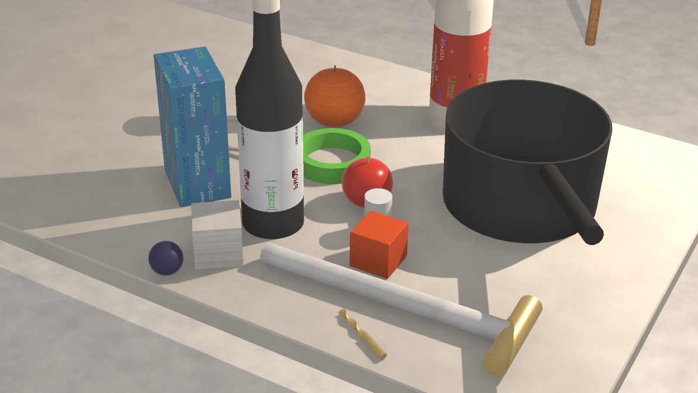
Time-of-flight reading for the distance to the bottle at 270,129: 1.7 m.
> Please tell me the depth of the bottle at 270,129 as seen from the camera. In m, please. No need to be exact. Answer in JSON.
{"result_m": 1.7}
